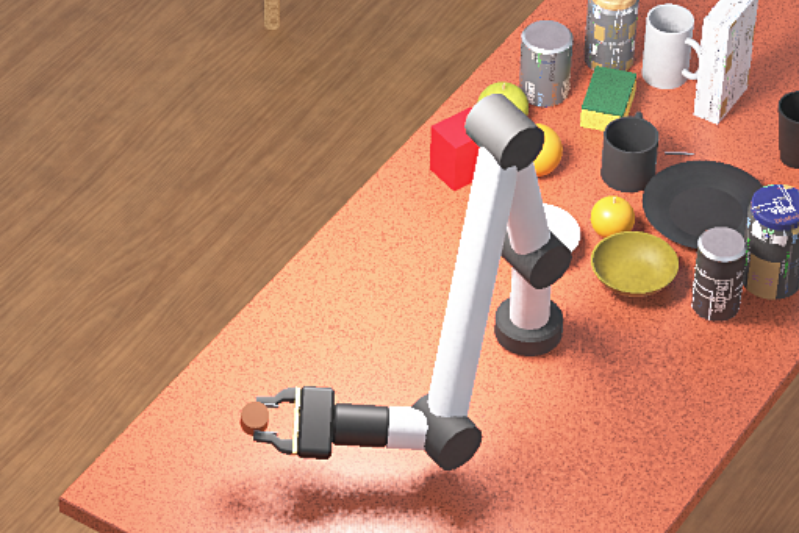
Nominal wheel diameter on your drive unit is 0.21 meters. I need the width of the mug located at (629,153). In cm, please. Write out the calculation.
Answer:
Depth ≈ 446.5 cm
Opposite edges: (602, 149), (655, 153)
Apparent size = √((655 − 602)² + (153 − 149)²) = 53 px
Focal length ≈ 3190 px
True size = depth × apparent size ÷ focal length = 446.5 × 53 ÷ 3190 = 7.4 cm
